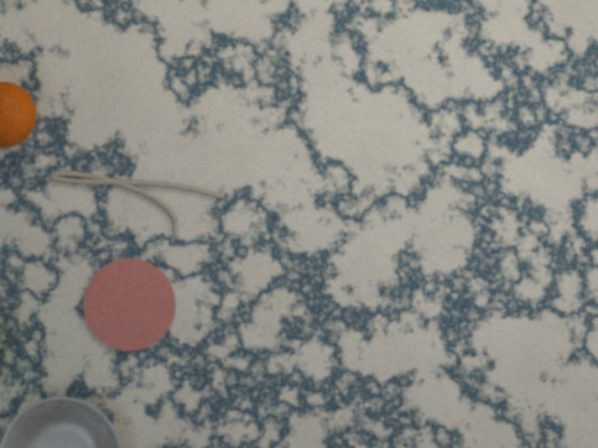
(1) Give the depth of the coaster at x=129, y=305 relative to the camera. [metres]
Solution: Roughly 2.28 m.
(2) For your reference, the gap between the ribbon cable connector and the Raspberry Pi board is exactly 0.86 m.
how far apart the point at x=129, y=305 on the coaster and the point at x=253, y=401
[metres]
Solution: Roughly 0.17 m.
